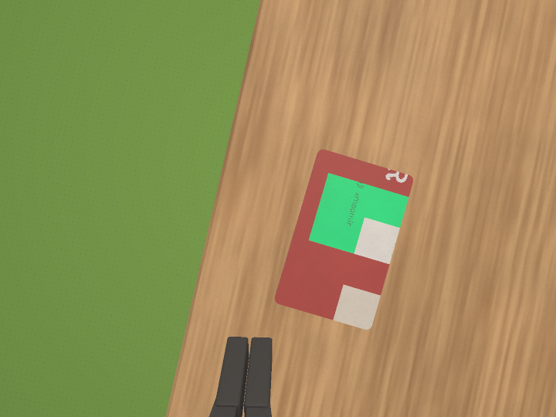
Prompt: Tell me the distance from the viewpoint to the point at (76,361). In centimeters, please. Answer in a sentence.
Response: I'd say 96.2 cm.

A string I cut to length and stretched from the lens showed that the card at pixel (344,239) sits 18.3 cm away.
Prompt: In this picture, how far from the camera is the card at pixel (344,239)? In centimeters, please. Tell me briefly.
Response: 18.3 cm.

